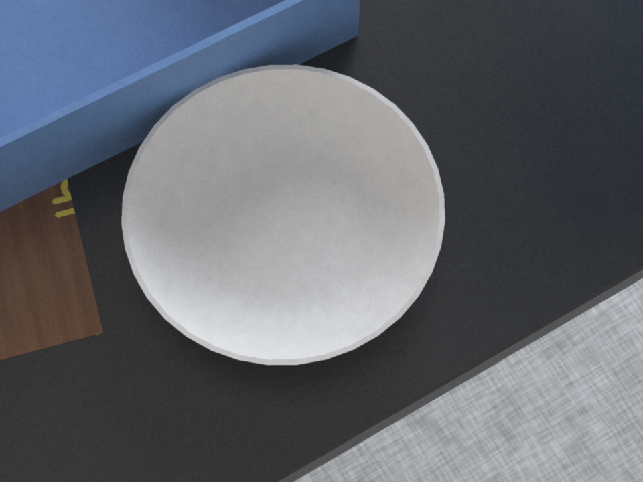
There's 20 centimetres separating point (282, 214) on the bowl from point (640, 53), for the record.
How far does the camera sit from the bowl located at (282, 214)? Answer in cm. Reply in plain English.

That's 66.8 cm.

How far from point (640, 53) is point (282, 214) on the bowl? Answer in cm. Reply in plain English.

Straight line: 20 cm.

